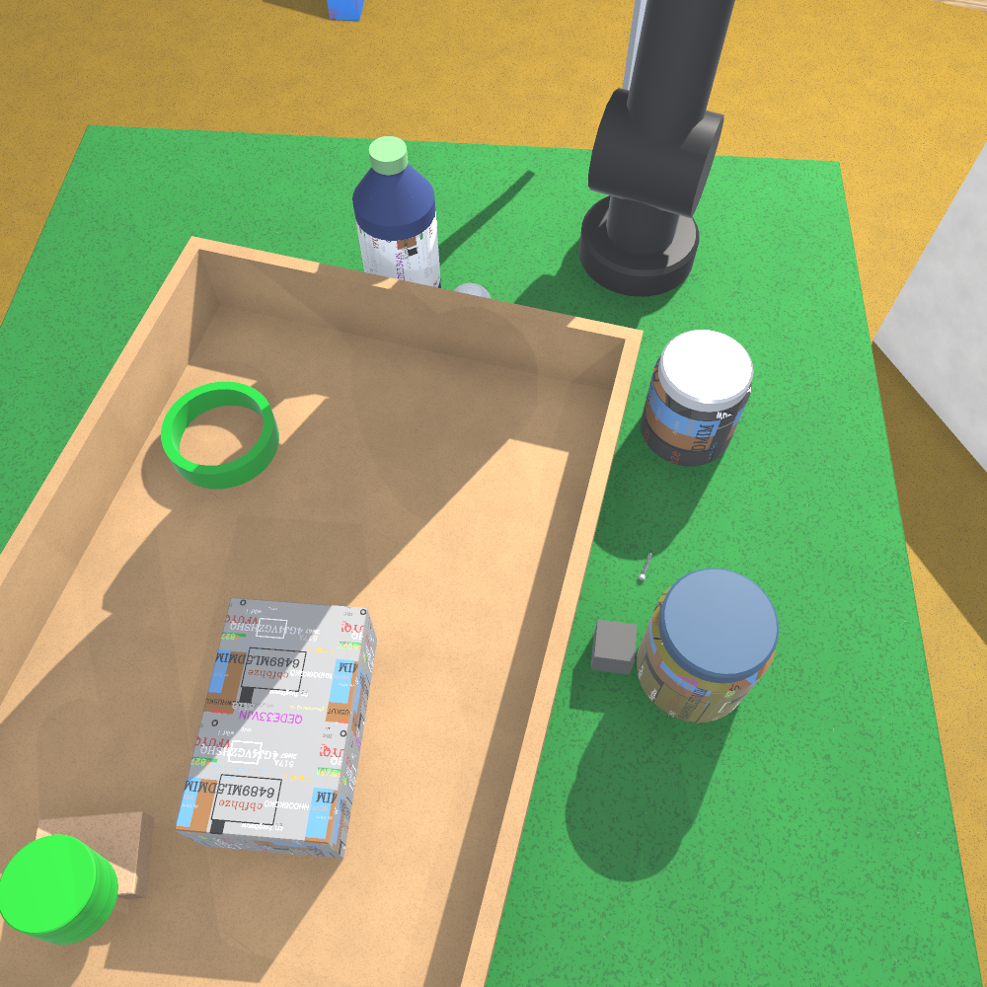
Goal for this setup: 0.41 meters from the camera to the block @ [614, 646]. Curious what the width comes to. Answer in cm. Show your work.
Distance ≈ 65.1 cm
Endpoints: (593, 644), (634, 649)
Size in the image = √((634 − 593)² + (649 − 644)²) = 41 px
Focal length ≈ 900 px
True size = distance × size in the image / focal length = 65.1 × 41 / 900 = 3.0 cm
